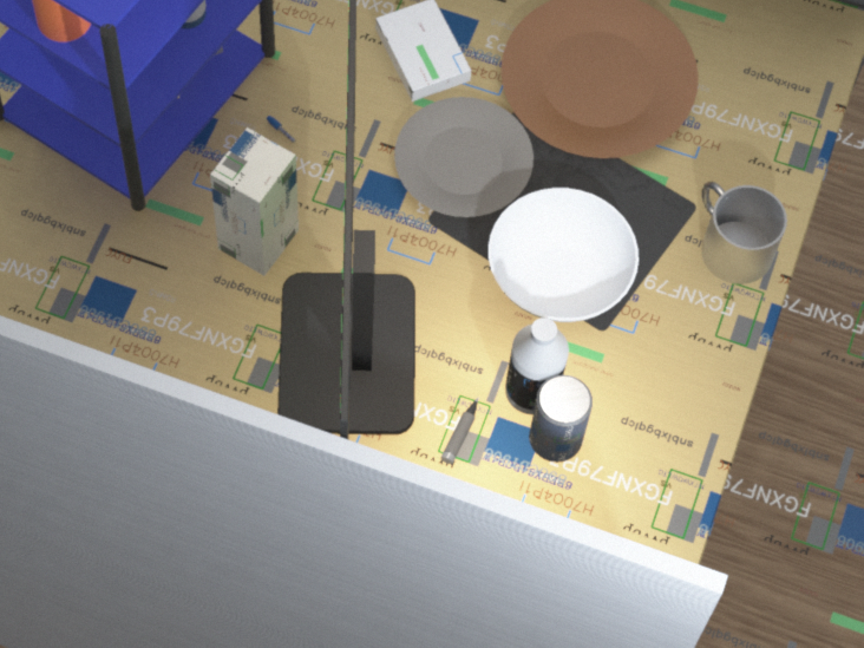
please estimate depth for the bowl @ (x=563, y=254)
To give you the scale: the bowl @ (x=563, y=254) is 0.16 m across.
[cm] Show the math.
Physical size = 16.0 cm, as given
Opposite edges: (512, 203), (613, 304)
Apparent size = √((613 - 512)² + (304 - 203)²) = 143 px
Focal length ≈ 2090 px
Depth = focal length · physical size / apparent size = 2090 · 16.0 / 143 = 233.8 cm
